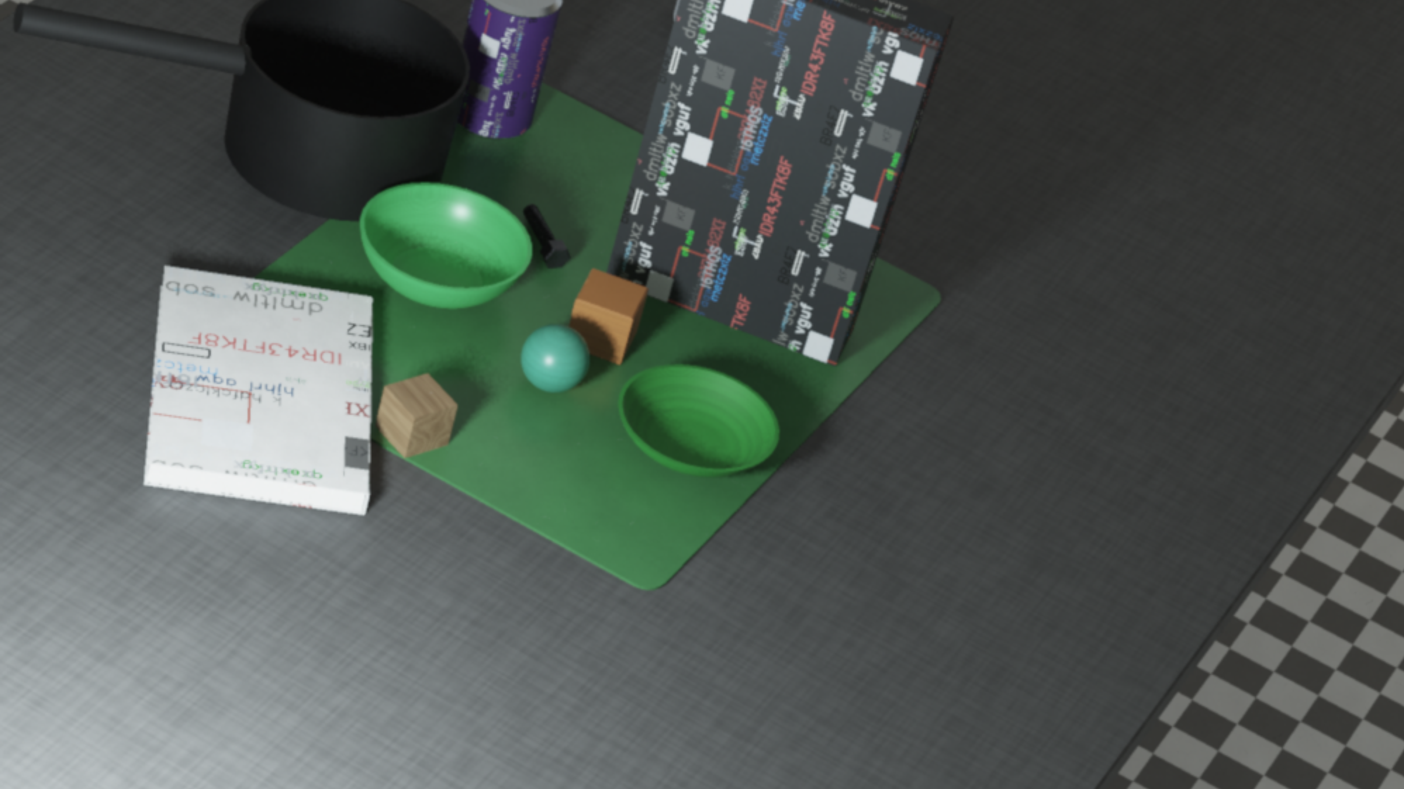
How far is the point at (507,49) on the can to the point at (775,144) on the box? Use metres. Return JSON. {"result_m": 0.3}
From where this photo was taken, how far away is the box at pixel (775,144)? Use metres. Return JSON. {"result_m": 2.8}
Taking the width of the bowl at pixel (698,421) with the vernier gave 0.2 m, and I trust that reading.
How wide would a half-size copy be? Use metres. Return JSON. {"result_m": 0.1}
